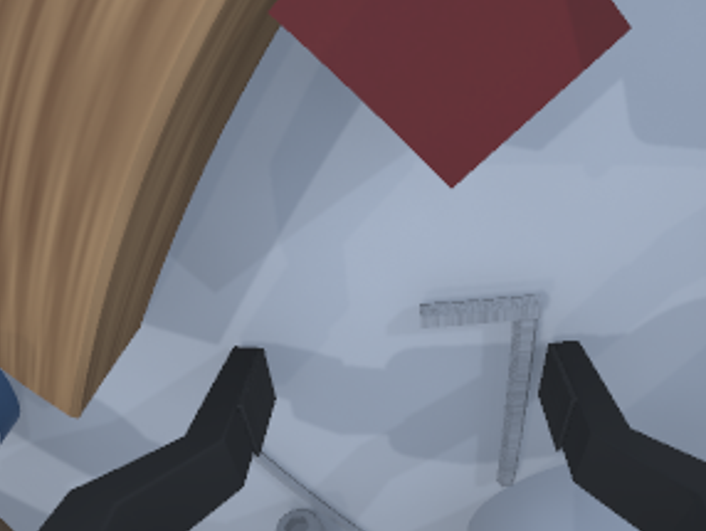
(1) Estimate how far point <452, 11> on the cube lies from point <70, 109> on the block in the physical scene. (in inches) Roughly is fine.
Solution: 2 inches
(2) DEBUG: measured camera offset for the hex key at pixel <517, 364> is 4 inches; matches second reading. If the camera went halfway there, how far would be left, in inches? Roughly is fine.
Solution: 2 inches
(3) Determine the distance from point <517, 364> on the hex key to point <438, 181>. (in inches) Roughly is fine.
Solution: 2 inches
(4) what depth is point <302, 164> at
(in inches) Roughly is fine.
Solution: 3 inches
